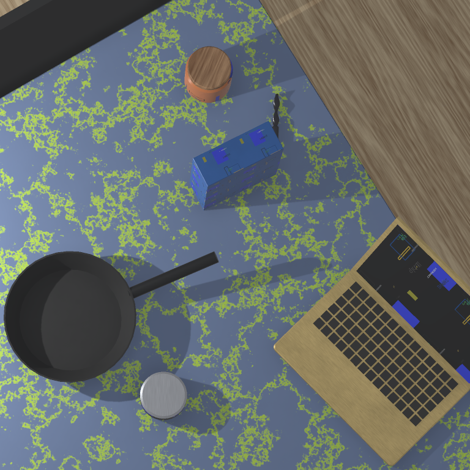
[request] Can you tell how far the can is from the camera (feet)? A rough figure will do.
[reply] 14
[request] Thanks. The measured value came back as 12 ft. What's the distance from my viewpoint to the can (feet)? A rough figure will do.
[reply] 12
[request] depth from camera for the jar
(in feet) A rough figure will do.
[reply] 12
